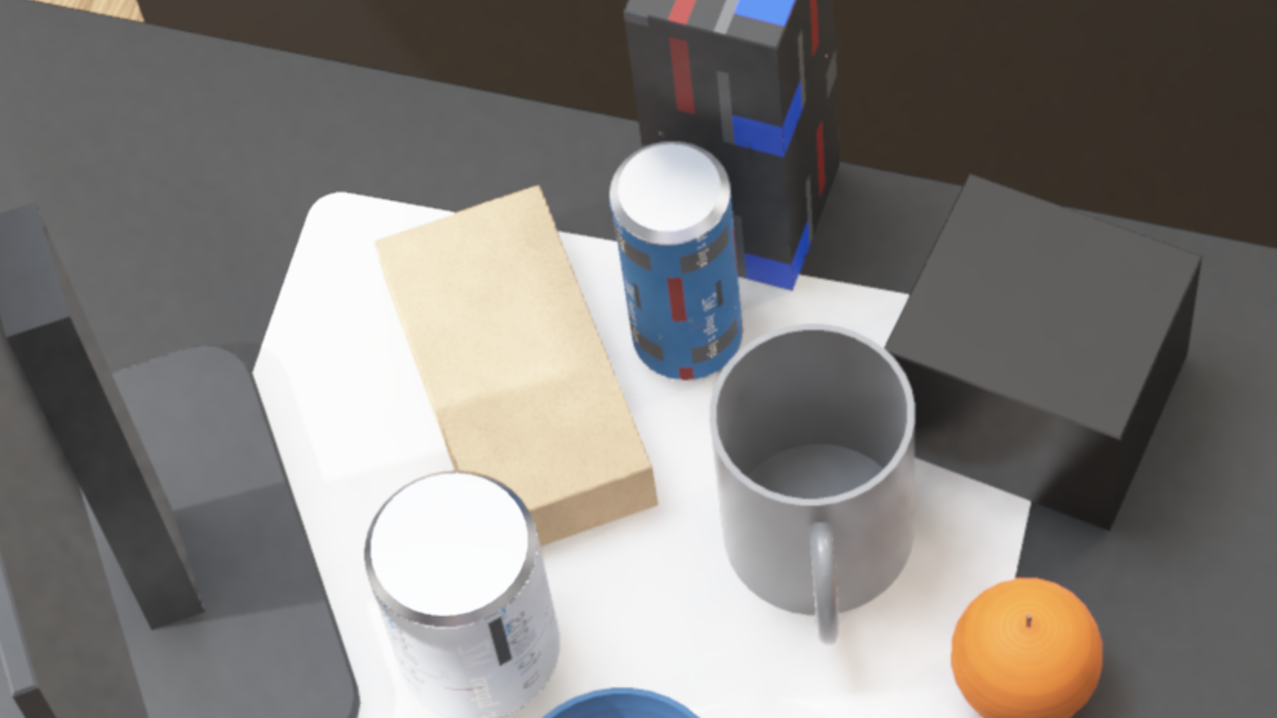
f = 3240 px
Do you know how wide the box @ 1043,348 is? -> about 0.4 feet
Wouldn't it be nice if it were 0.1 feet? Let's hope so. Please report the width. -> about 0.4 feet
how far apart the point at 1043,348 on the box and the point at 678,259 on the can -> about 0.5 feet
